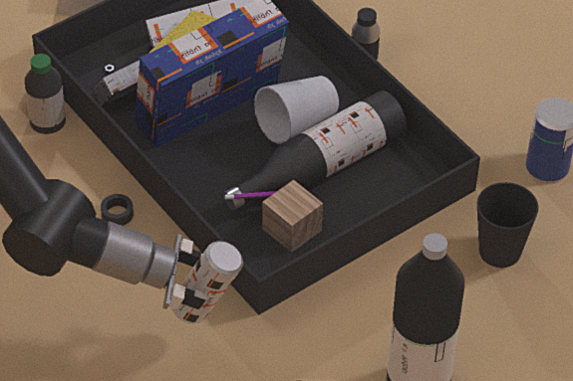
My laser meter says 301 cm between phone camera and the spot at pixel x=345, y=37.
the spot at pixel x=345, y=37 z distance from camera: 301 cm.
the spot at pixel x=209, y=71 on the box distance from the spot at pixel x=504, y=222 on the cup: 51 cm.
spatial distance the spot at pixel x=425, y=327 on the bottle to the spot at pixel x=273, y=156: 49 cm.
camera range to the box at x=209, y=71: 286 cm.
